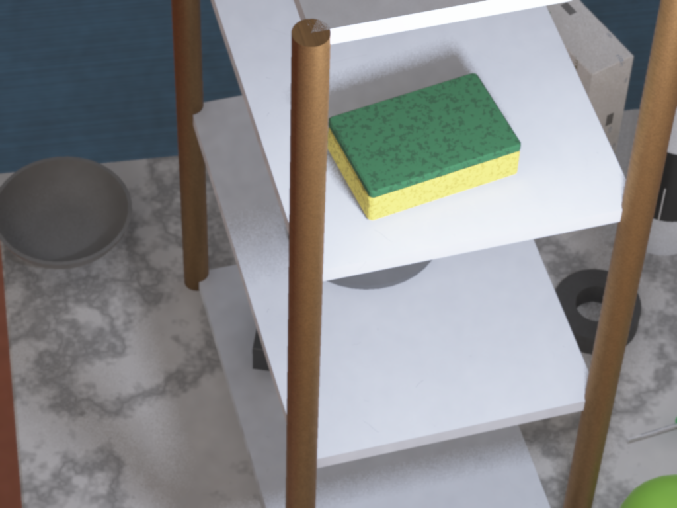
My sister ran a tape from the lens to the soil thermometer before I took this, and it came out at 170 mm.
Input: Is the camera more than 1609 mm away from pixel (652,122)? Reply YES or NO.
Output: NO
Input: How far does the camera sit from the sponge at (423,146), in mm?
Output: around 1230 mm
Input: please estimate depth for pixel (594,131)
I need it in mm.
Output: around 1274 mm
